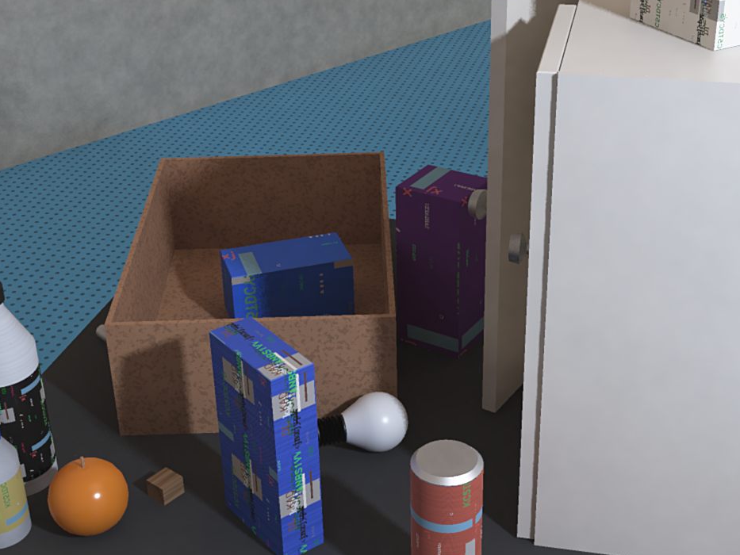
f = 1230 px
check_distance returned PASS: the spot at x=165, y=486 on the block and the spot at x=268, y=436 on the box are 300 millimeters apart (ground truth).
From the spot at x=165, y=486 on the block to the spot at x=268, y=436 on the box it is 300 millimeters.
